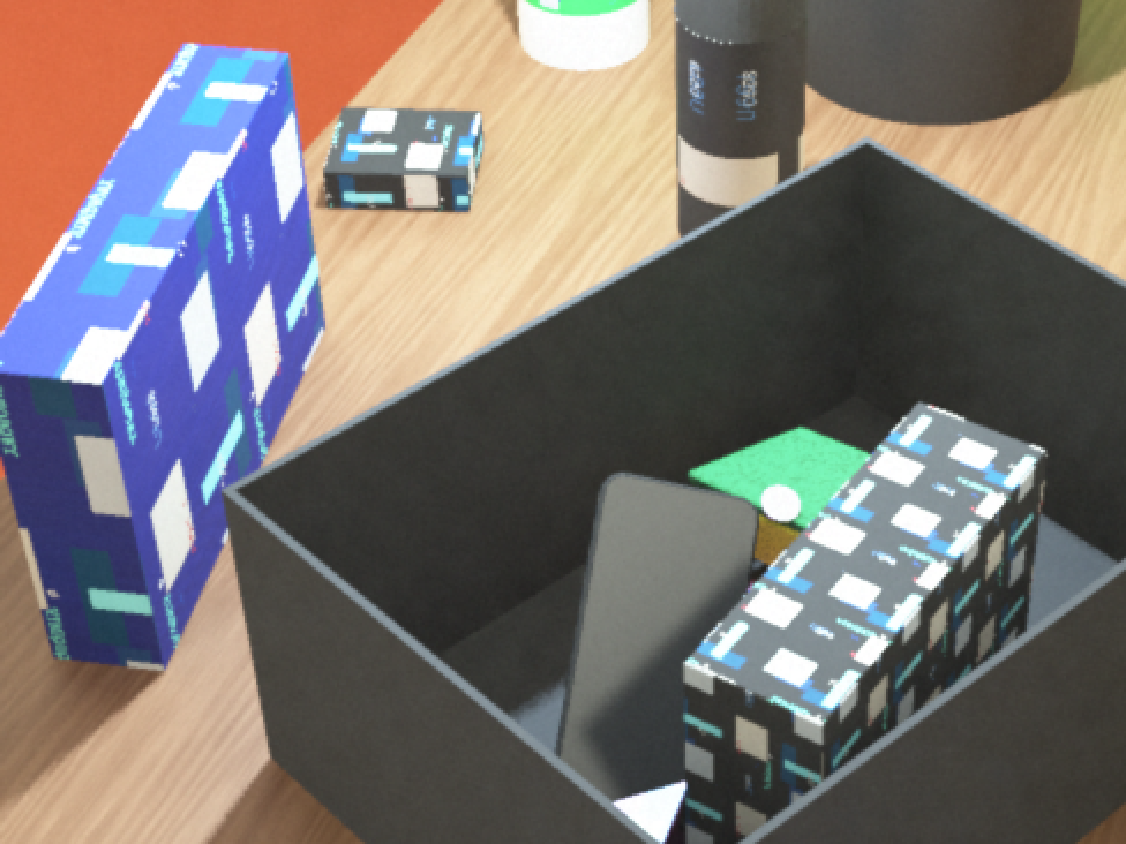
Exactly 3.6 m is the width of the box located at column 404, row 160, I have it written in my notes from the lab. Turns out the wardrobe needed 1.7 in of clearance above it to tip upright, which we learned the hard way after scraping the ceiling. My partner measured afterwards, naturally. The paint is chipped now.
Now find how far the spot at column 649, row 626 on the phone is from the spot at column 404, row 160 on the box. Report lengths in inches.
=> approx 19.5 in
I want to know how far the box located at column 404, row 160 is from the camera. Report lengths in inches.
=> Estimated at 58.7 in.
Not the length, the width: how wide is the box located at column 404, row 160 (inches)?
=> I think there's been a mix-up: it looks like 3.6 in, not 3.6 m.
